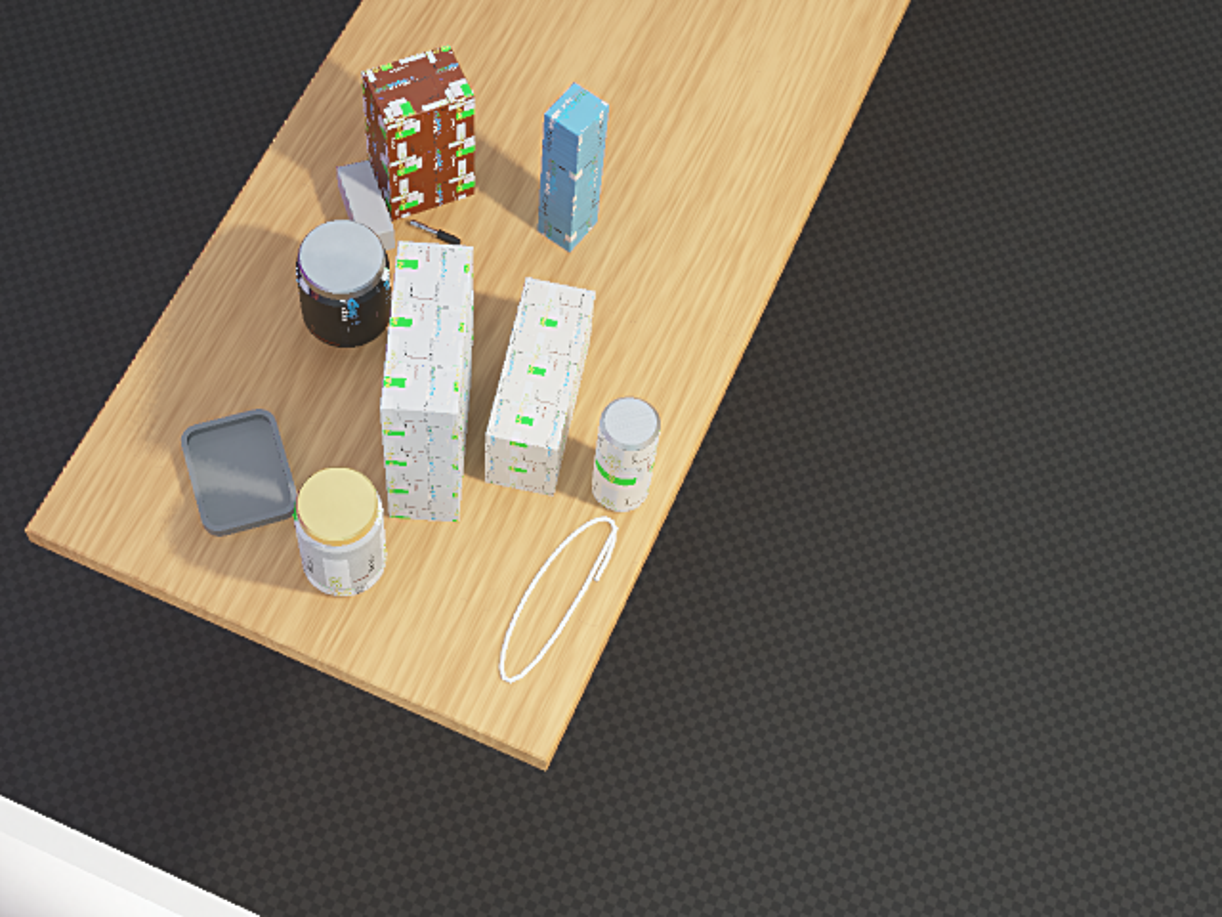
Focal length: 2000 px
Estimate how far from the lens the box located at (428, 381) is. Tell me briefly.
I'd estimate 1.64 m.
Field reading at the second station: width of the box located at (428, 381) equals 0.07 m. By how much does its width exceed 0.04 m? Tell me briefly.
Going by the figure you gave, it's 0.03 m.
